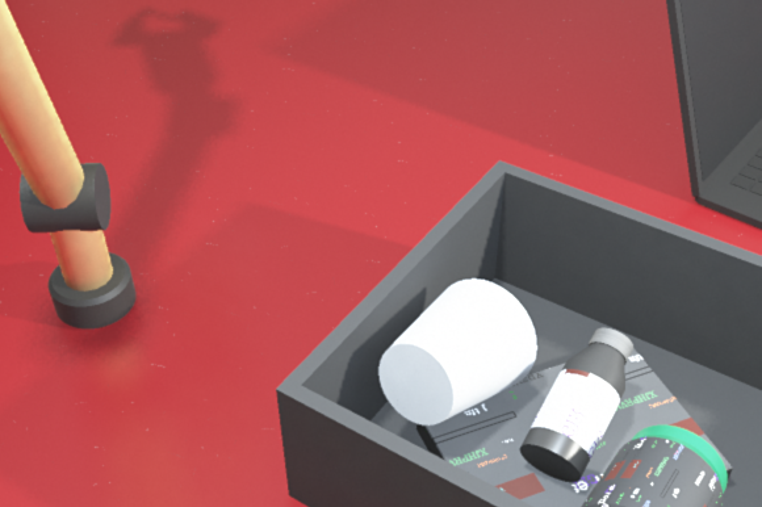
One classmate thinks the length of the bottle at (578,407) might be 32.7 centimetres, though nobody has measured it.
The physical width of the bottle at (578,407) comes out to 4.5 centimetres.
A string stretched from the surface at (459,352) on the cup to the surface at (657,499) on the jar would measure 16.2 centimetres.
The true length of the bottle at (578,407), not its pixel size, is 11.5 centimetres.
